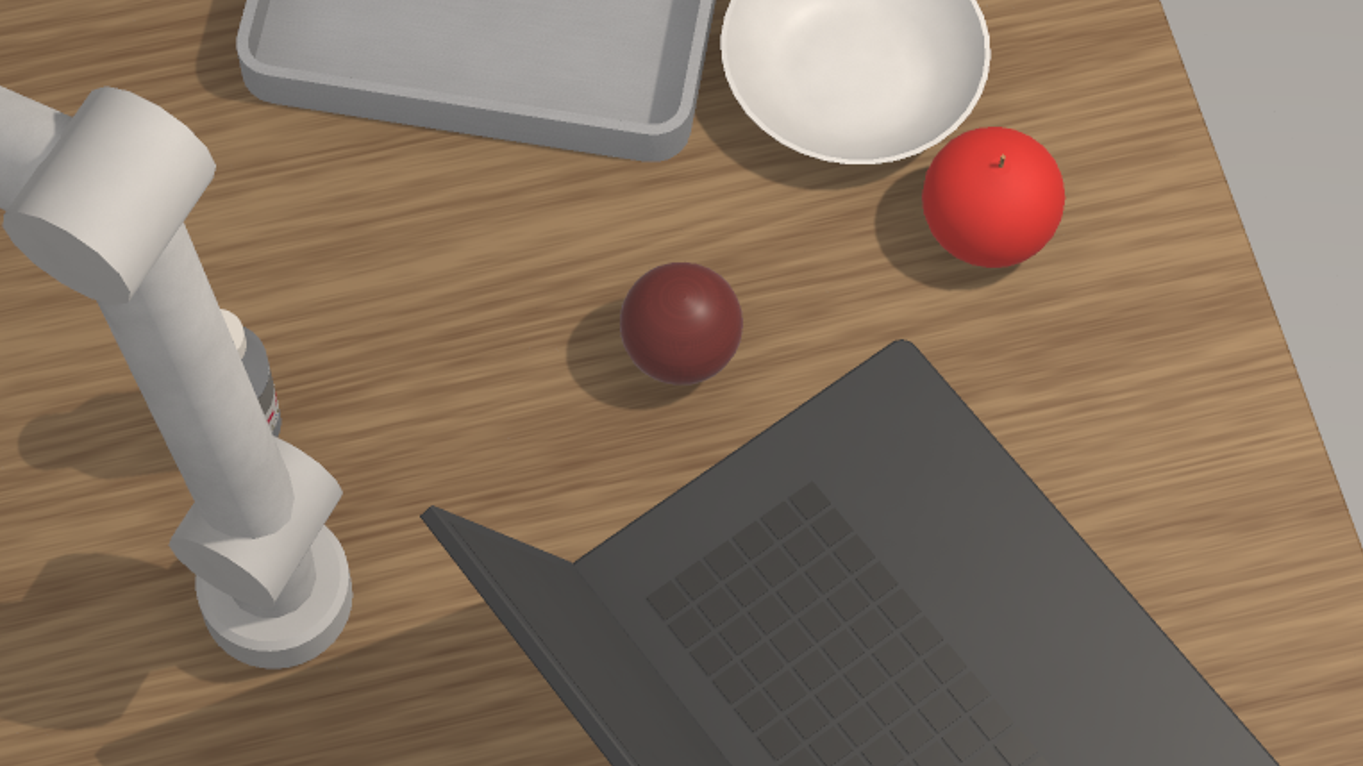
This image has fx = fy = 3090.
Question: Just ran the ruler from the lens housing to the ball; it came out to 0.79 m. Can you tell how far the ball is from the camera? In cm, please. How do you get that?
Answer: Distance from the camera = 79.0 cm, as given
Answer: 79.0 cm
